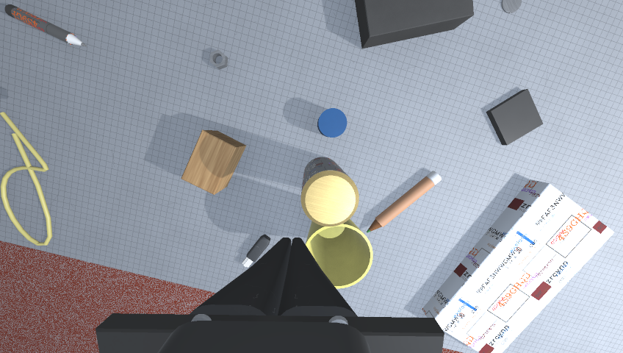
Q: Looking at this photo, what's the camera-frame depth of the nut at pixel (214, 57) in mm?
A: 305 millimeters.
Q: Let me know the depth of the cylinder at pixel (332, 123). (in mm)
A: 291 millimeters.
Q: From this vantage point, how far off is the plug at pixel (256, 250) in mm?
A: 345 millimeters.
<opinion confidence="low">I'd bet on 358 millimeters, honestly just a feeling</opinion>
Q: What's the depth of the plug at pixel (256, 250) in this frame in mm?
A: 345 millimeters.
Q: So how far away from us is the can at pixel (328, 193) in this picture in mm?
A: 207 millimeters.
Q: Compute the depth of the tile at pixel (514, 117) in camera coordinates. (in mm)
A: 320 millimeters.
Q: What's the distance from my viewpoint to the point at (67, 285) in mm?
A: 1207 millimeters.
